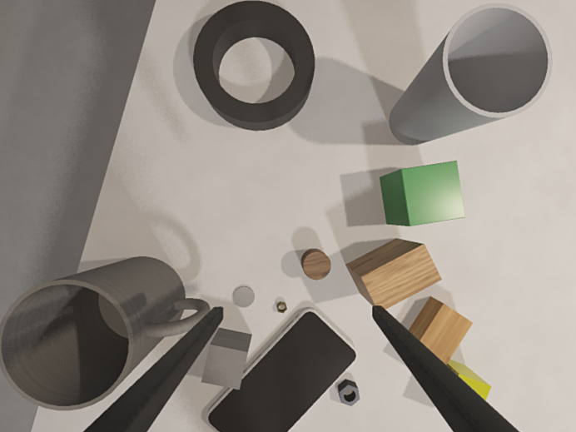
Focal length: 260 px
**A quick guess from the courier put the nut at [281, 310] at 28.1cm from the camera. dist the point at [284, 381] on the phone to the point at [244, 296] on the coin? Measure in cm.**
9.3cm

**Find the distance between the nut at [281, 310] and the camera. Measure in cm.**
26.1cm

